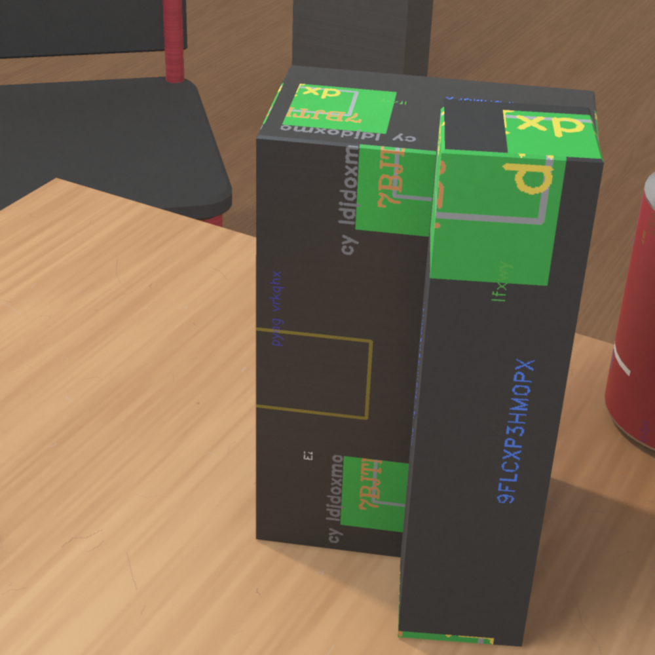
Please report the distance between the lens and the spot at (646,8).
Somewhere near 364.5cm.
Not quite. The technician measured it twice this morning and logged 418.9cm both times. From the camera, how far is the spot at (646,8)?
That's 418.9cm.
